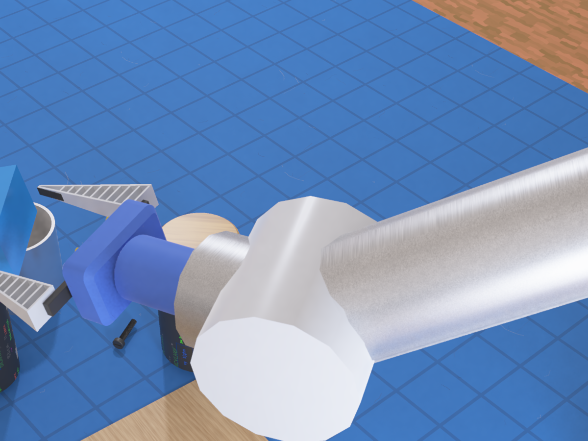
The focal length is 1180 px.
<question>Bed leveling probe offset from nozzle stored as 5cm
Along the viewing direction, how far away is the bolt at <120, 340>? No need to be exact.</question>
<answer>110cm.</answer>
